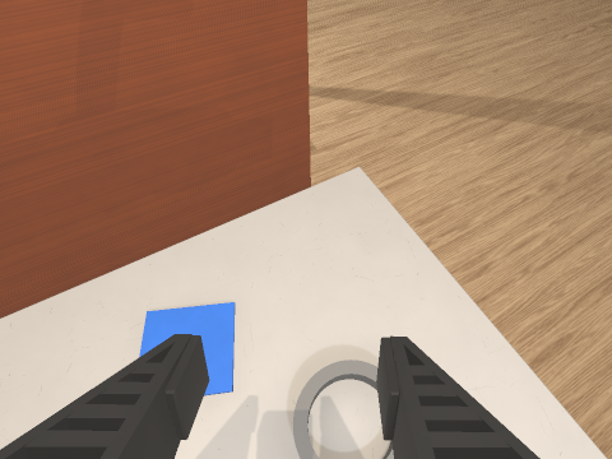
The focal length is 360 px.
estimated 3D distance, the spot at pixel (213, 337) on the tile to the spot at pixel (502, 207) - 54.3 inches
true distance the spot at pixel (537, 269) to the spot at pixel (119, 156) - 52.6 inches
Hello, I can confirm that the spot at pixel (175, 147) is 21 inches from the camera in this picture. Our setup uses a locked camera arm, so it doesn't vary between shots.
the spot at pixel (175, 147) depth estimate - 21 inches
